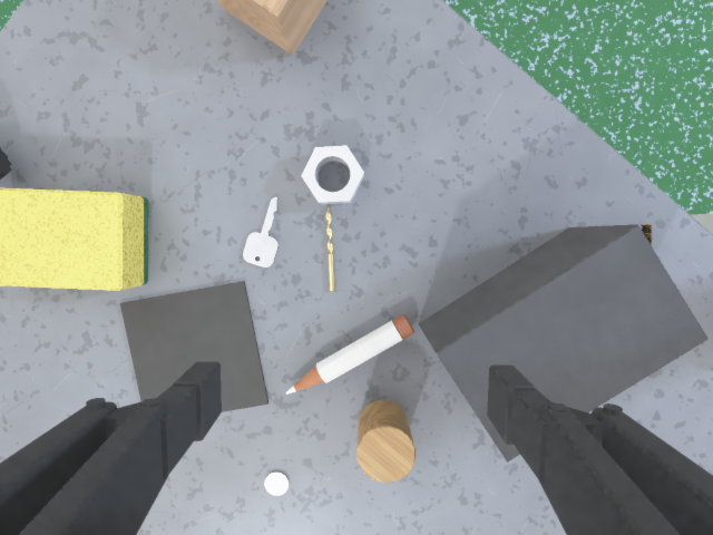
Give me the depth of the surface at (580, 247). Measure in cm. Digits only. 27.4
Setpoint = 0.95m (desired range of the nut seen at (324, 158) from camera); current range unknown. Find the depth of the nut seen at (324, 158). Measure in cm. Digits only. 31.9
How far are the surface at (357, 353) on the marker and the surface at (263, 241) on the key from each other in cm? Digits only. 10.9
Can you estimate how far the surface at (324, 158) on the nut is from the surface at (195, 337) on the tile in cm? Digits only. 16.7
